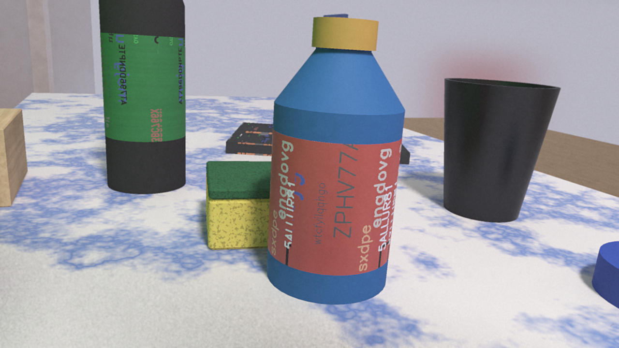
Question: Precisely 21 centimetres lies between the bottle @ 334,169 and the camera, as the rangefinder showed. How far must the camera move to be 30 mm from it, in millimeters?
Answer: It works out to 180 mm.

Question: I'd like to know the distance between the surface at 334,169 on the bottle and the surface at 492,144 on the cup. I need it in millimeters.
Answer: Straight line: 169 mm.

